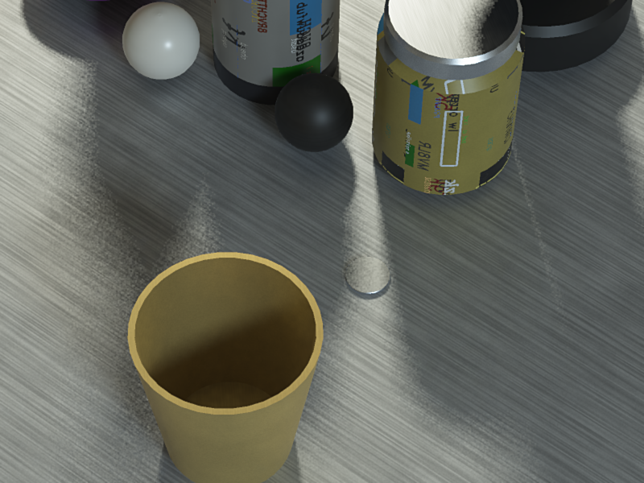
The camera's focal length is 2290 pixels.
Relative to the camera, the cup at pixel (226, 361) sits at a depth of 107 cm.
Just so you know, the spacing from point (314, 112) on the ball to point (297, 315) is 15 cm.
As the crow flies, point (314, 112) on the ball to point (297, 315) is 15 cm.
